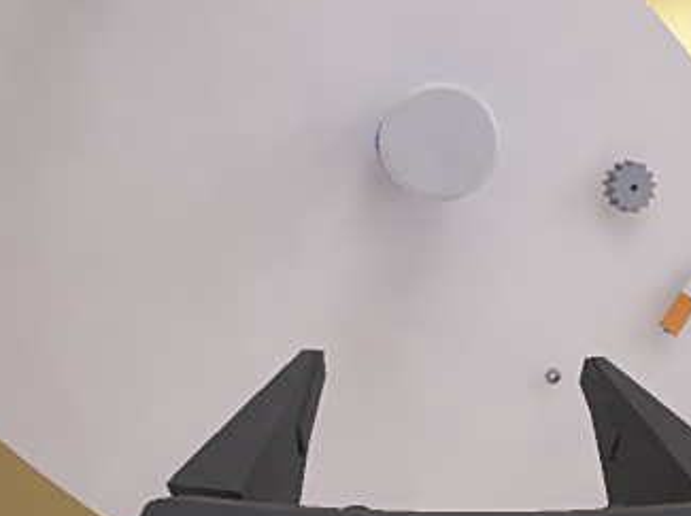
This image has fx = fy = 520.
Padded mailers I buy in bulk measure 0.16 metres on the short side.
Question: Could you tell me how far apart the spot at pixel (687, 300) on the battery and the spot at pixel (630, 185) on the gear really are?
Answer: roughly 0.12 metres

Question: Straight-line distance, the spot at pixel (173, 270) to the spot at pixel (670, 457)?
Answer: roughly 0.399 metres

